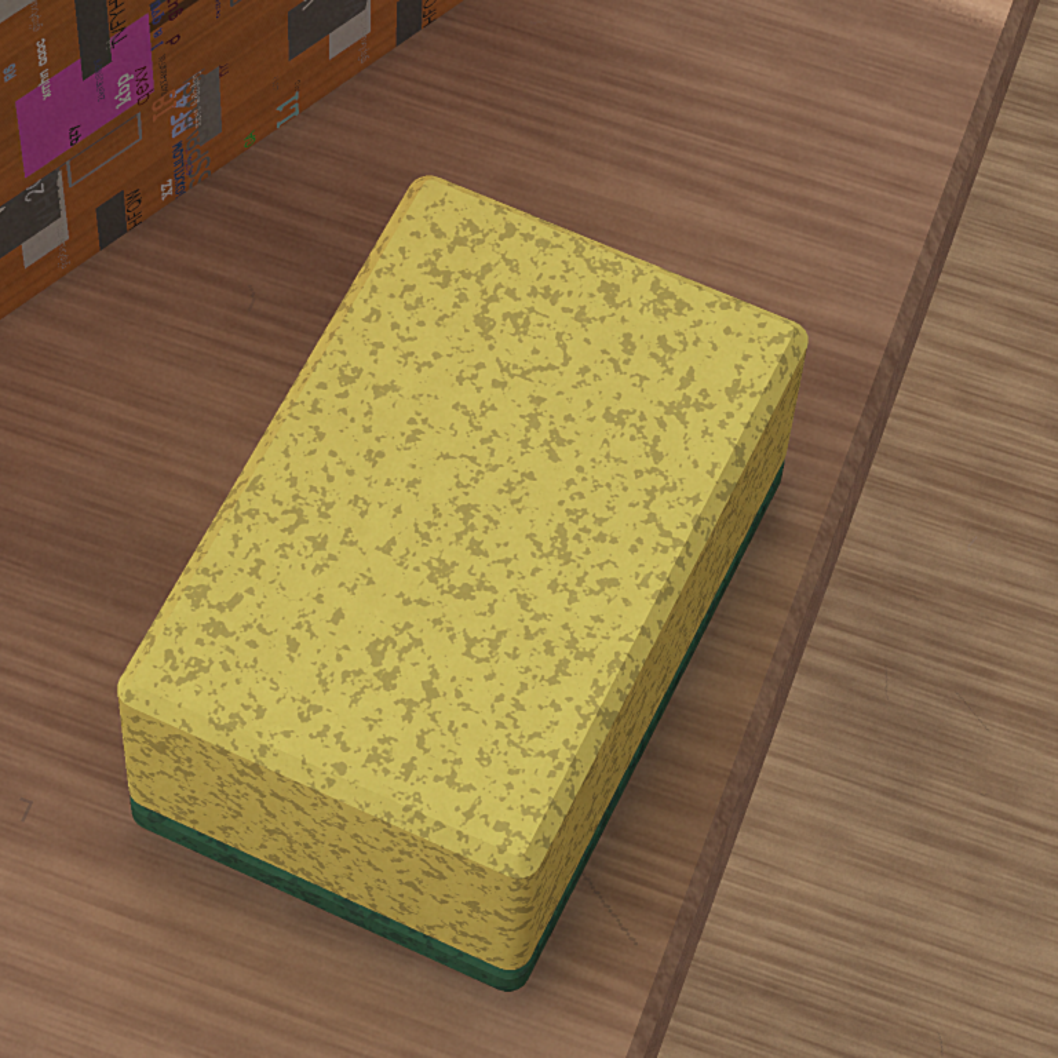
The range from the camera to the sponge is 0.47 m.
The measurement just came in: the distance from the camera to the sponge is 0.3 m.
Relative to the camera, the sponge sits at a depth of 0.3 m.
